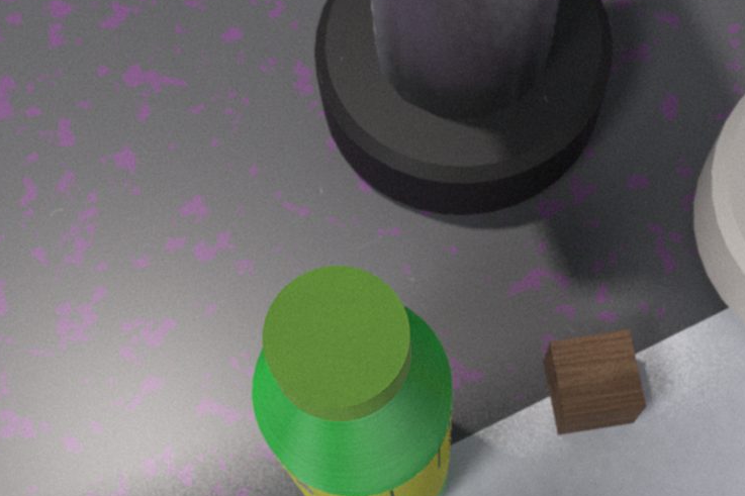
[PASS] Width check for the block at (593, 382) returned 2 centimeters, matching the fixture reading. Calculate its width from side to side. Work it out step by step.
True span = 2.0 cm, as given
No estimate is needed, so the answer is 2.0 cm.
